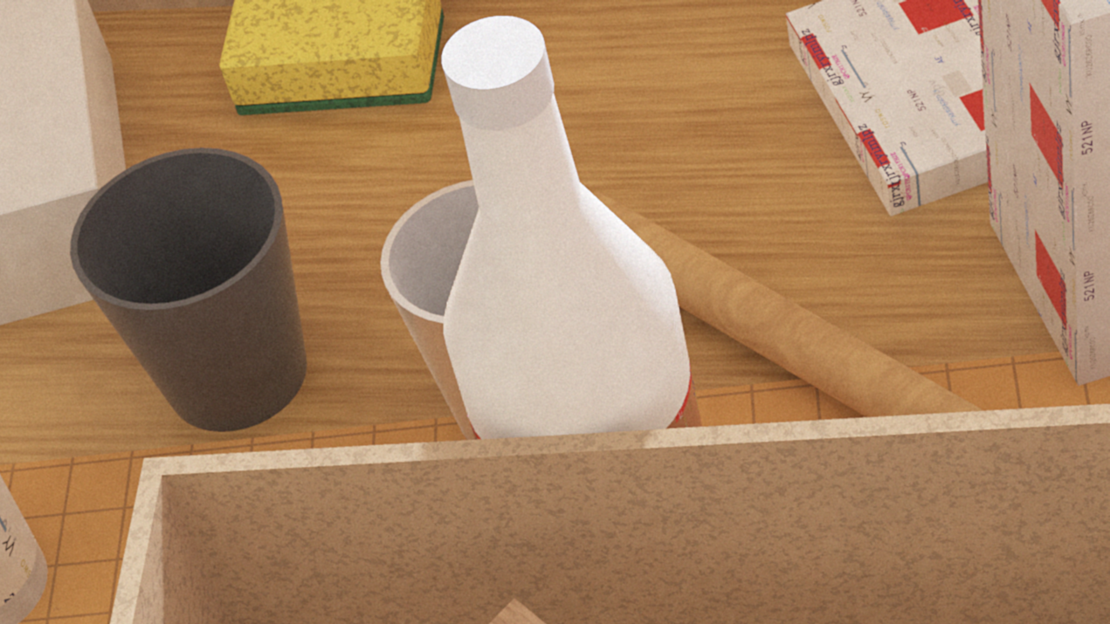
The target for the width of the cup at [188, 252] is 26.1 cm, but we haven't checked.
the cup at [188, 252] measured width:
8.1 cm
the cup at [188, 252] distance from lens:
106.6 cm
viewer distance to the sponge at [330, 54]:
114.9 cm
